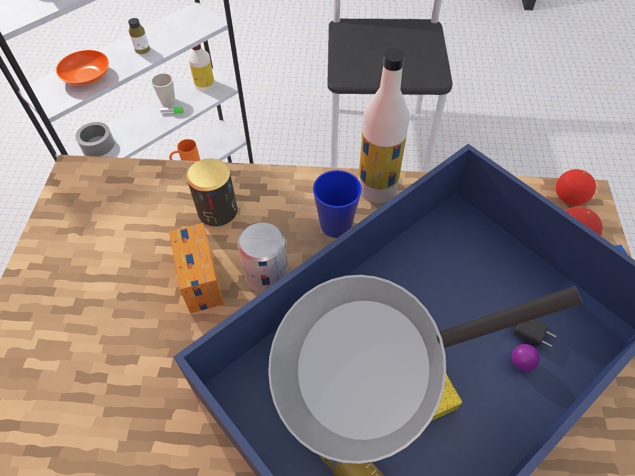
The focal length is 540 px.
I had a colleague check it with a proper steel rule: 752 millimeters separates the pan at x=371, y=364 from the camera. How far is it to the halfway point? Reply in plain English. Going by the figure you gave, it's 376 millimeters.
